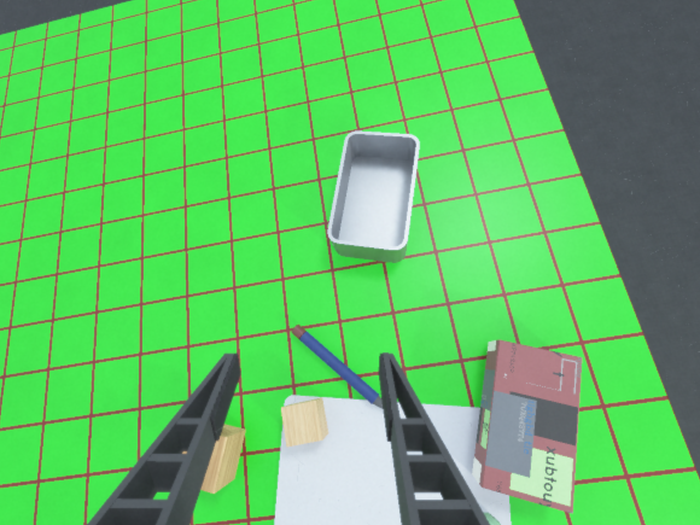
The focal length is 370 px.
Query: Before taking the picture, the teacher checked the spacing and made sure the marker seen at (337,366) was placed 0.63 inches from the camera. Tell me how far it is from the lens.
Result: I think there's been a mix-up: it looks like 14.2 inches, not 0.63 inches.
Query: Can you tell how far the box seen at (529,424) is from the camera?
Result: around 12.1 inches
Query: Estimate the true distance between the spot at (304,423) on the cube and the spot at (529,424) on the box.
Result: around 7.2 inches
